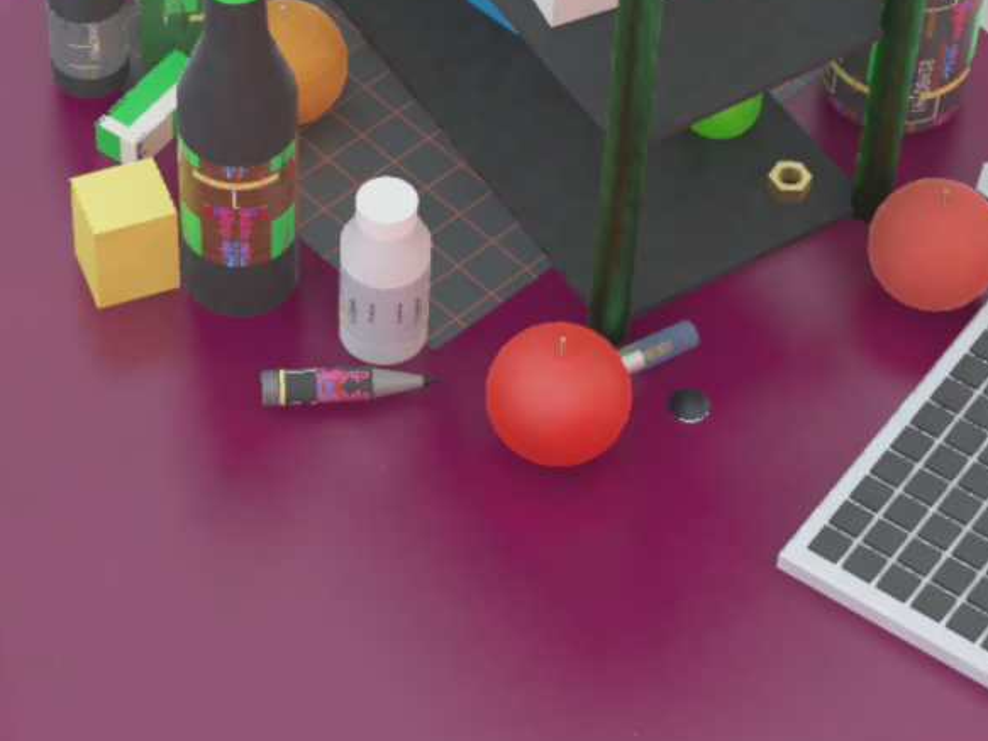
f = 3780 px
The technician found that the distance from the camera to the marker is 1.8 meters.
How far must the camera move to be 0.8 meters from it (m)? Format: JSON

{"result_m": 1}

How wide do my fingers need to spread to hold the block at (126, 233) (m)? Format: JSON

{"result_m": 0.05}

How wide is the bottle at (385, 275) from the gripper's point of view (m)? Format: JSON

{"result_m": 0.04}

